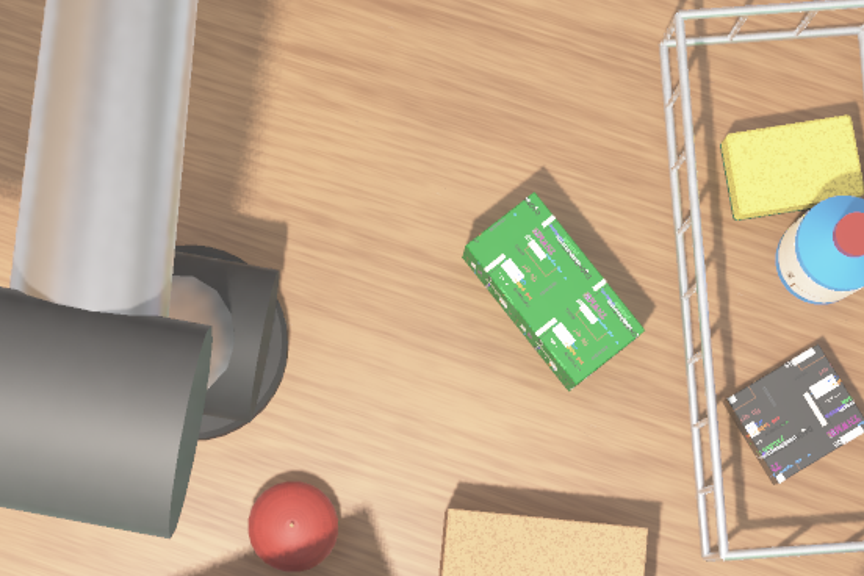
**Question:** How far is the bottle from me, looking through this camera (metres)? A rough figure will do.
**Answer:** 1.7

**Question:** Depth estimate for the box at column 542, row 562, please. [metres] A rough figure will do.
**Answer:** 1.8

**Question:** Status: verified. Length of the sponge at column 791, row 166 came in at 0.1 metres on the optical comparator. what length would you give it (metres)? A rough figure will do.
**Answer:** 0.1

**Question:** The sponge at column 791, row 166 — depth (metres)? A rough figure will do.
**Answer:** 1.9

